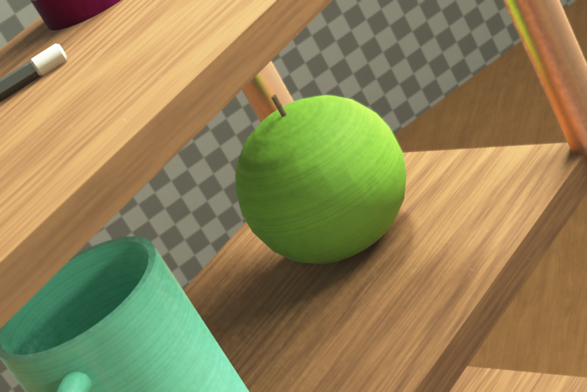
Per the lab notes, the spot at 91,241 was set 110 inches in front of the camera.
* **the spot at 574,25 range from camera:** 121.1 inches.
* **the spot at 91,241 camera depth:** 110 inches.
